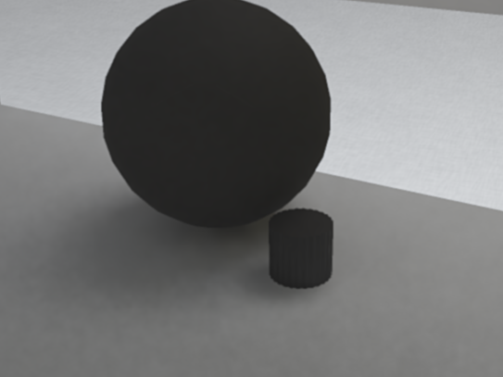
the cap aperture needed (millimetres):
17
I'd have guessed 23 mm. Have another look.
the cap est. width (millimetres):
17
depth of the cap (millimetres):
257
